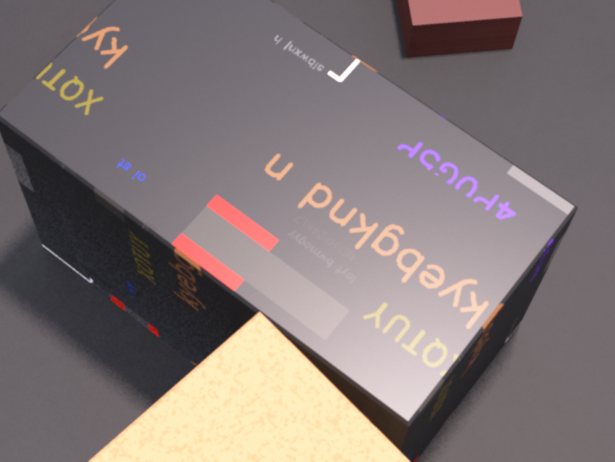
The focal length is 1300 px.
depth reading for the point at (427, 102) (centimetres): 41.8
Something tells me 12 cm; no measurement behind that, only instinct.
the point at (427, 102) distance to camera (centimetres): 41.8
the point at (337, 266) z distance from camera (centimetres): 30.5
